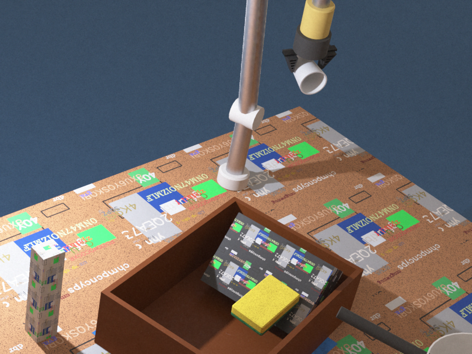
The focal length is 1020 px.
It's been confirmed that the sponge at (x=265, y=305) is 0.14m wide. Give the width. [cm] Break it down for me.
True size = 14.0 cm (as stated)
So the width is 14.0 cm.
